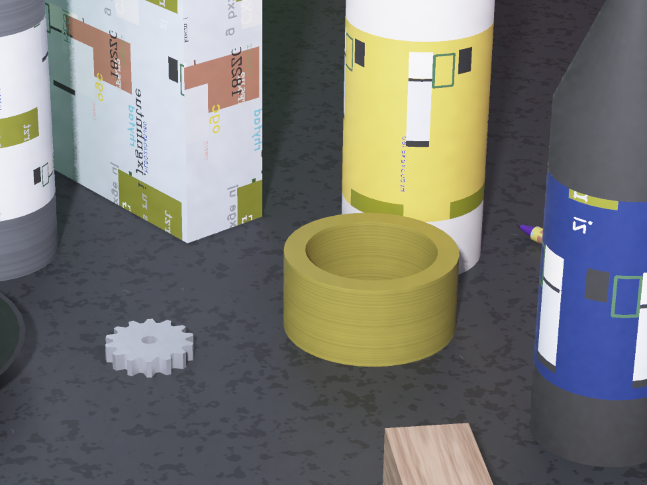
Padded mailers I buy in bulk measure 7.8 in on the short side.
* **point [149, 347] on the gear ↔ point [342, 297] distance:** 4 in
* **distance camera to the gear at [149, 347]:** 42 in
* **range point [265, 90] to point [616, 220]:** 22 in
